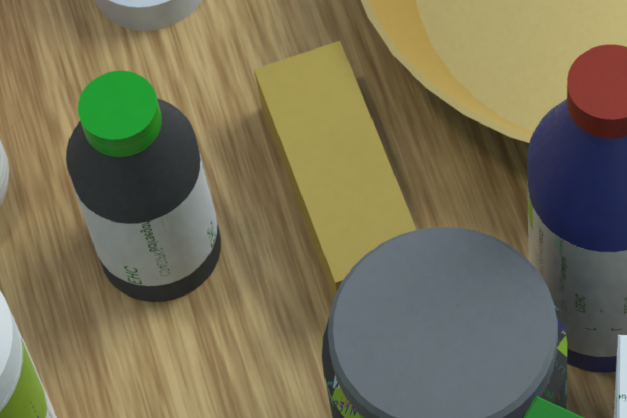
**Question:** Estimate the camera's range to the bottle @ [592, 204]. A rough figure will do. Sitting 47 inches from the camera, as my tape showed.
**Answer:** 47 inches

